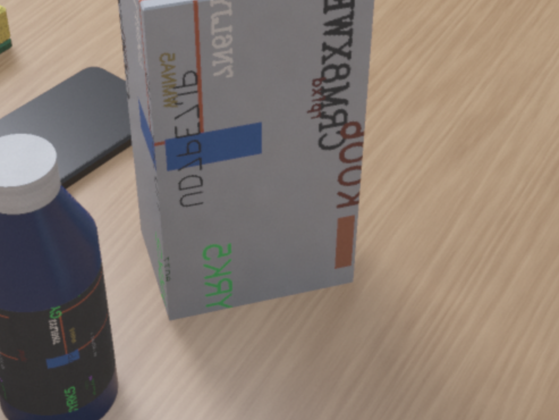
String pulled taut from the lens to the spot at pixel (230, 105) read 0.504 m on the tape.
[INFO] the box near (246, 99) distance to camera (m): 0.505
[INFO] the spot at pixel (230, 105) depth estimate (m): 0.504
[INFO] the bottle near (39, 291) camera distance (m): 0.463
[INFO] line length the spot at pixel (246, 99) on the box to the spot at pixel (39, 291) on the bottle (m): 0.125
